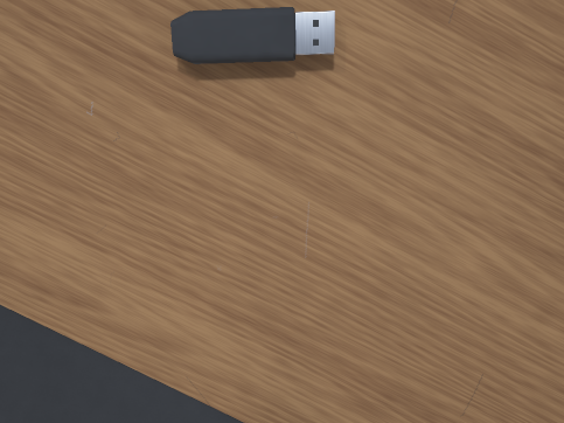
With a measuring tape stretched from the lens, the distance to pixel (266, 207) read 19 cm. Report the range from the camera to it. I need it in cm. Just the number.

19

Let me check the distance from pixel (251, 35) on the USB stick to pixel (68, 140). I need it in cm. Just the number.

7.2

